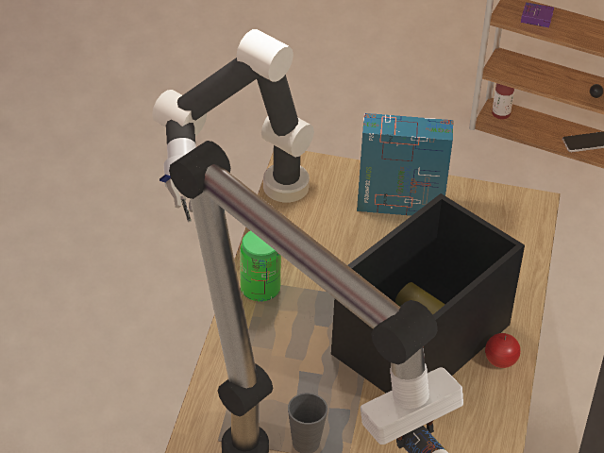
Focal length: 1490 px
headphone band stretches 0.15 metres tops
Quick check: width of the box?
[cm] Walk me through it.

Depth ≈ 301.9 cm
Opposite edges: (361, 162), (448, 169)
Apparent span = √((448 - 361)² + (169 - 162)²) = 87 px
Real span = depth × apparent span / focal length = 301.9 × 87 / 1490 = 17.6 cm
